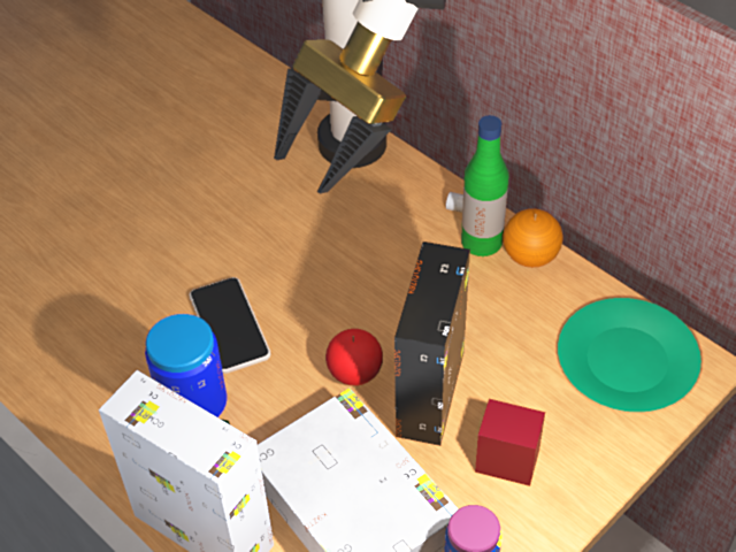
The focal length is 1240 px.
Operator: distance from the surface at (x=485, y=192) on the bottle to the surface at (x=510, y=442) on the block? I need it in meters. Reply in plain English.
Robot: ~0.37 m
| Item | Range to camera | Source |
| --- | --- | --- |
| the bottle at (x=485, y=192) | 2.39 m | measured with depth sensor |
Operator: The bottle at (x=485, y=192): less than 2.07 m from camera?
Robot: no
